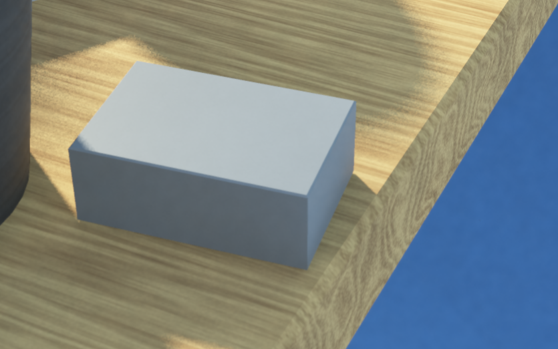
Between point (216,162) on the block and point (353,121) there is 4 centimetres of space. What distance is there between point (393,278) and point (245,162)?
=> approx. 103 centimetres
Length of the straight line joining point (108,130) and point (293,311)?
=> approx. 6 centimetres
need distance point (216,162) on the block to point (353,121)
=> 4 centimetres
